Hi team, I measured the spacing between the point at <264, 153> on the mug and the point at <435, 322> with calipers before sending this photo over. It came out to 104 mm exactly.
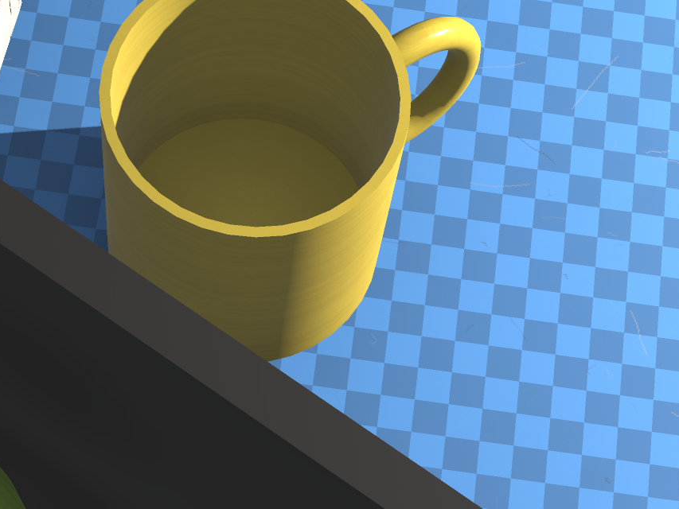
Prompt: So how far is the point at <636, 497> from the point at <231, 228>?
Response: 221 mm.

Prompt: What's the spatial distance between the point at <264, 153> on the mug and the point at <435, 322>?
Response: 104 mm.

